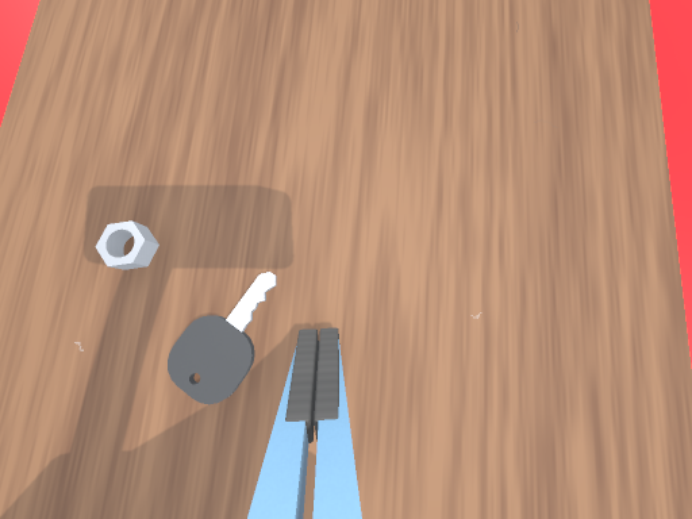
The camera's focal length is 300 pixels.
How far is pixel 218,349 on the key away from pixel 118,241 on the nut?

about 5.8 cm

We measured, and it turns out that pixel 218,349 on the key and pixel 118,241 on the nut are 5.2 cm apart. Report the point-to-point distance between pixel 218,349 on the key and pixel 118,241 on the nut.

5.2 cm

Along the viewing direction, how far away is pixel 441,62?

about 11.7 cm

